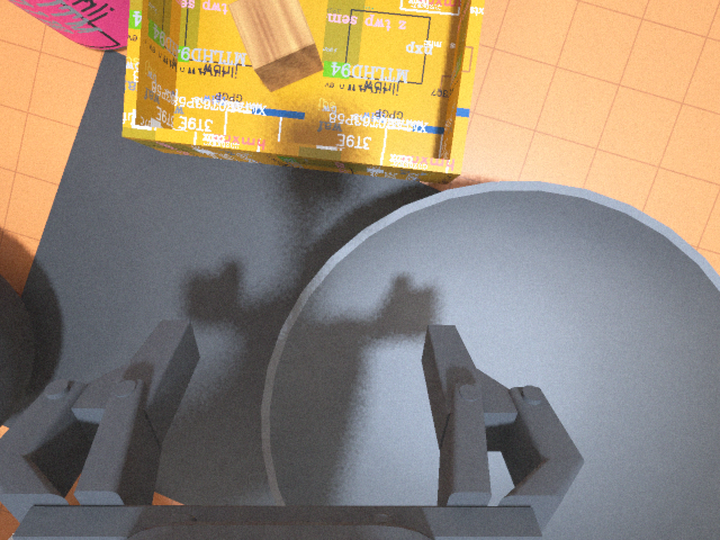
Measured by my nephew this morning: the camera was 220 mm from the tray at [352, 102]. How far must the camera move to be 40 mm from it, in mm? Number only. 180
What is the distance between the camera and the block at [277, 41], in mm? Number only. 188
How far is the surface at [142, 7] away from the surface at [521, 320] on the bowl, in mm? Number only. 248
